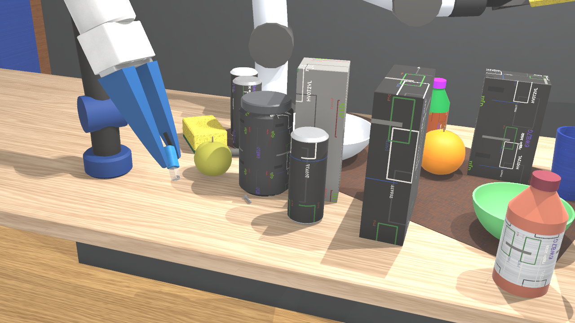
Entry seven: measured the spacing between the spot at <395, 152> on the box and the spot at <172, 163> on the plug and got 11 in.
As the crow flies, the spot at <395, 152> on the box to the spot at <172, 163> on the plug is 11 in.
